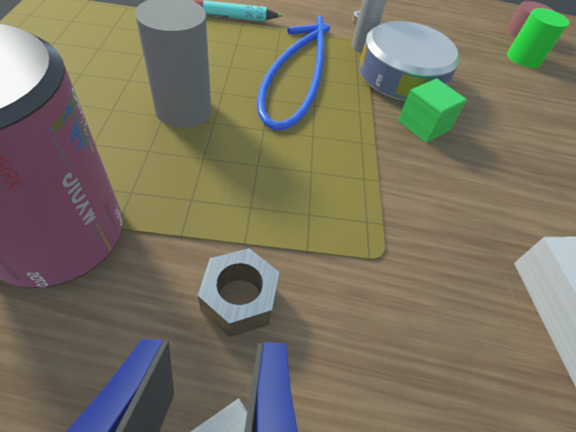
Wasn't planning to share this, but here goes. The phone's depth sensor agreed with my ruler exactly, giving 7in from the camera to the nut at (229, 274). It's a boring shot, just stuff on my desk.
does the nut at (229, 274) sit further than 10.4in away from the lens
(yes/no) No
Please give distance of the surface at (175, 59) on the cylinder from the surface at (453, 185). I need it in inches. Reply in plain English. It comes to 7in.
